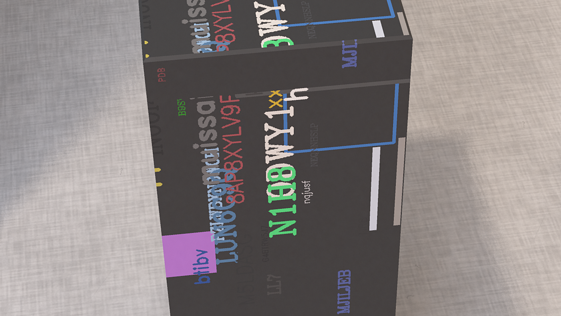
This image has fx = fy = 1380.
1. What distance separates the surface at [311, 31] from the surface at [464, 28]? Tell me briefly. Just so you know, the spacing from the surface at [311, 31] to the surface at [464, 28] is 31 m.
About 30.6 cm, going by the photo. Is 31 m a typo?
